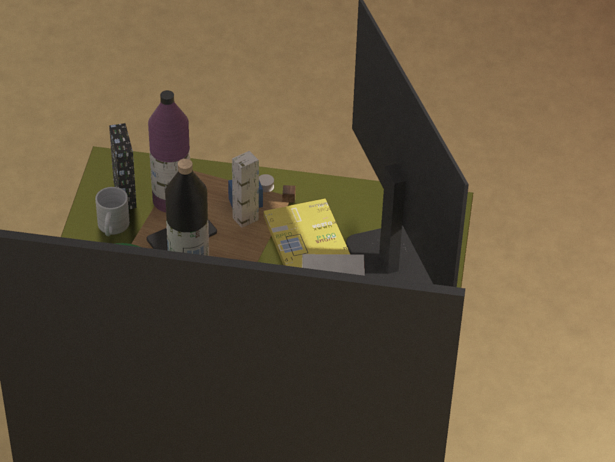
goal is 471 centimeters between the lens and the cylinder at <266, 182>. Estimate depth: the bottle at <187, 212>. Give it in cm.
It's 366 centimeters away.
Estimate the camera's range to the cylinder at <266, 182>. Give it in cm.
Depth: 401 centimeters.
